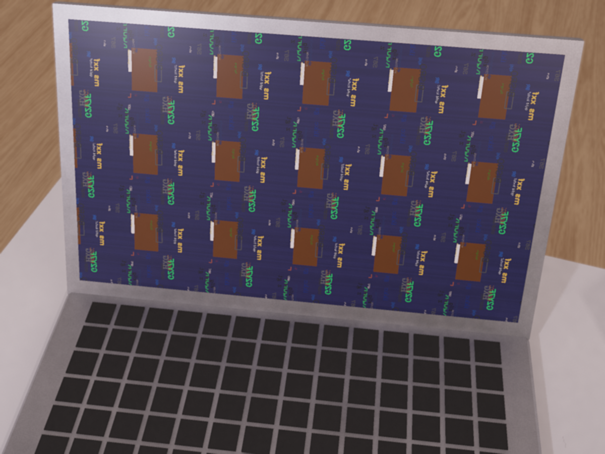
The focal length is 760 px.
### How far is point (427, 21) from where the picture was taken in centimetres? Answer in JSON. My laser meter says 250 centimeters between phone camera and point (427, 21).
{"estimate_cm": 250}

